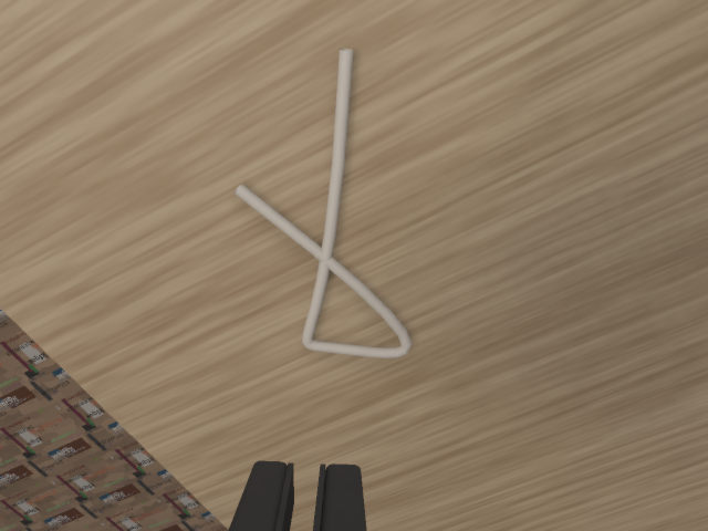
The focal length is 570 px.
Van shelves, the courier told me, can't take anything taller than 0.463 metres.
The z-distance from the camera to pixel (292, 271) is 0.315 metres.
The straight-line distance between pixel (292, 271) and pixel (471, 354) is 0.122 metres.
